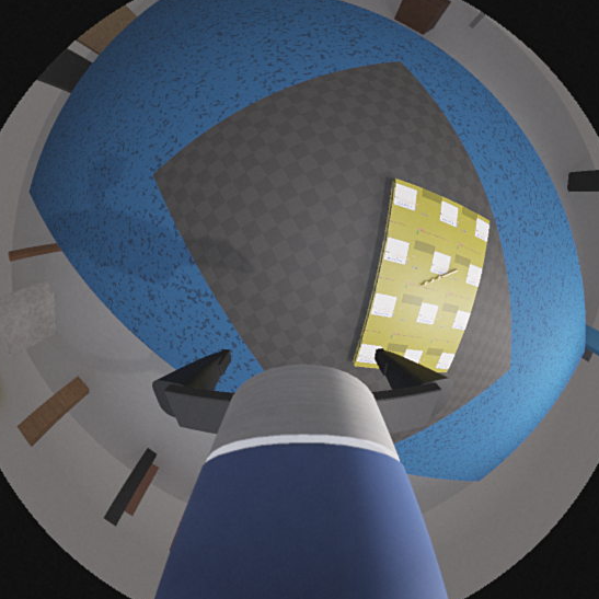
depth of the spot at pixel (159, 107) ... 0.167 meters
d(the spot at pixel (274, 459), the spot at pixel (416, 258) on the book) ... 0.233 meters
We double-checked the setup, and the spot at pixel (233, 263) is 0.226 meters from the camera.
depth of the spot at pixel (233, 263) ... 0.226 meters
